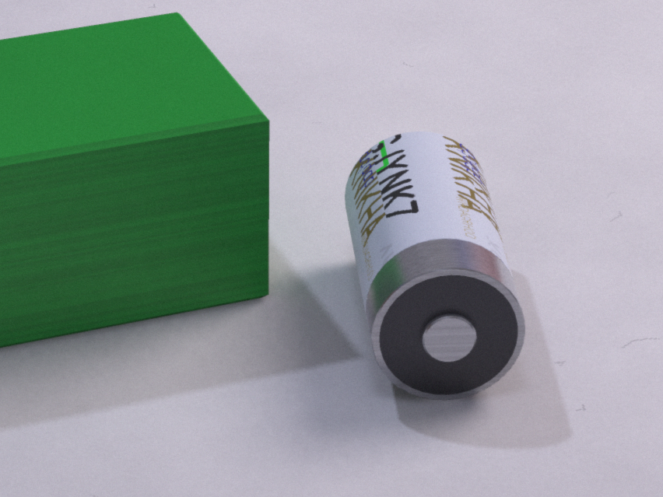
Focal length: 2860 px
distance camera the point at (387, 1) 62.6 cm.
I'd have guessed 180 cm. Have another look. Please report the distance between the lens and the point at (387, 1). 62.6 cm.
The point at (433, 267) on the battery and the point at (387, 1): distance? 16.3 cm.
